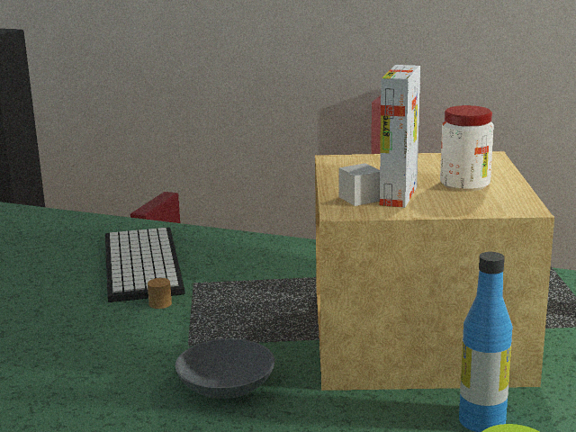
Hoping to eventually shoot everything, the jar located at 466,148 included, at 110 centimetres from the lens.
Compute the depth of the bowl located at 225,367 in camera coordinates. 132.5 centimetres.
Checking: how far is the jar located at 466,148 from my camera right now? 126 centimetres.
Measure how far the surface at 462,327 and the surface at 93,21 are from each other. 339.3 centimetres.
